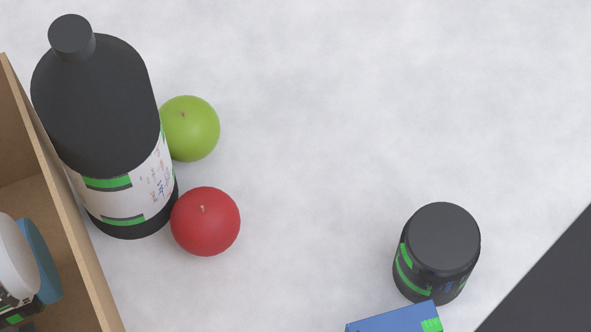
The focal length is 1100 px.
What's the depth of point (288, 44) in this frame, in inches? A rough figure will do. 43
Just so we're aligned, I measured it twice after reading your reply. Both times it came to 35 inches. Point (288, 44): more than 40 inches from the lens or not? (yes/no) No
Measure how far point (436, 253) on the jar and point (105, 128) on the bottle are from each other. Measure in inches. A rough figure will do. 9
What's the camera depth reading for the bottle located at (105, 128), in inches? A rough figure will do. 26
